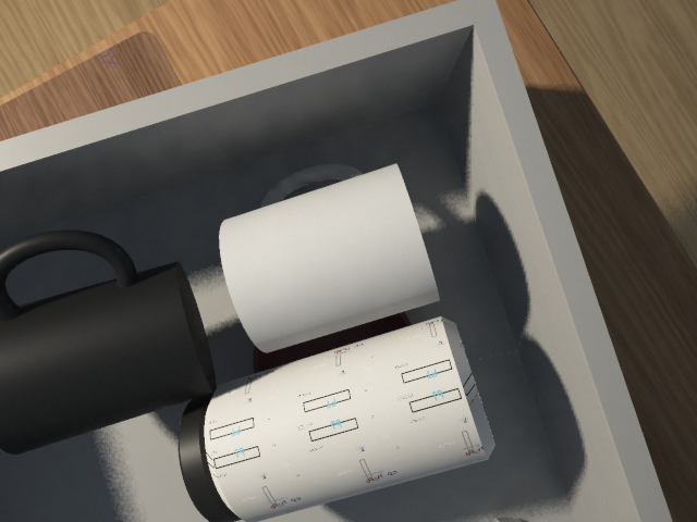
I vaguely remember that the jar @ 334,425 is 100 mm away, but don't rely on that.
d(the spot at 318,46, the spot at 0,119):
252 mm
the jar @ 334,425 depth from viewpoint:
280 mm
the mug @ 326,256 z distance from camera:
286 mm
